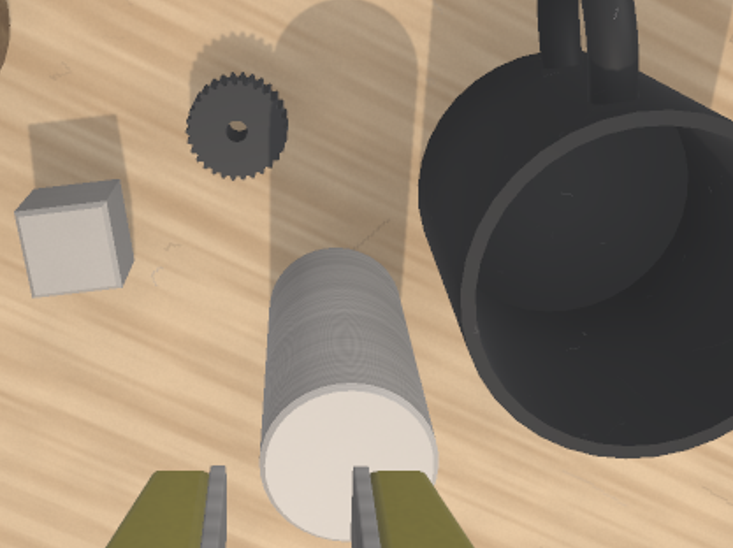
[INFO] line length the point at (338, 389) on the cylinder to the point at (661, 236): 121 mm
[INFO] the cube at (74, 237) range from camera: 258 mm
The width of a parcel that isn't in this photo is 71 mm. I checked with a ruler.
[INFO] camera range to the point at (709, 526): 326 mm
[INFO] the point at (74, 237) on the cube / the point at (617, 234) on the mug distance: 143 mm
